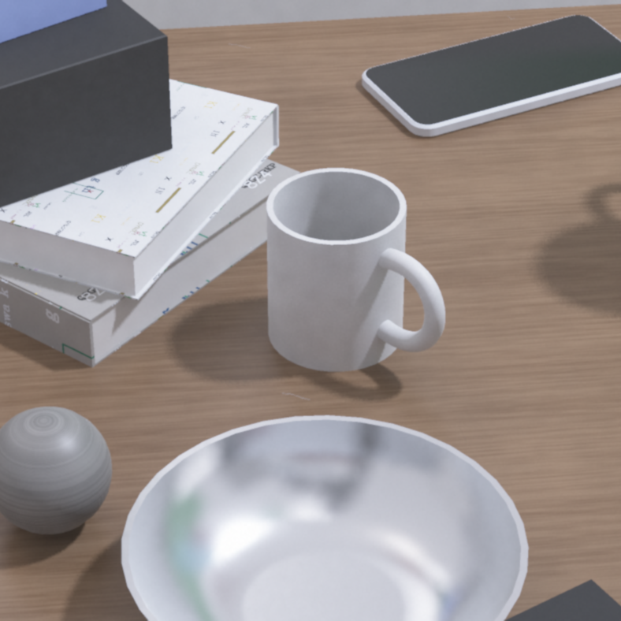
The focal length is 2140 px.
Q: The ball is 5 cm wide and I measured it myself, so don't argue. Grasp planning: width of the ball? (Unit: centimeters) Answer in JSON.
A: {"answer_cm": 5}
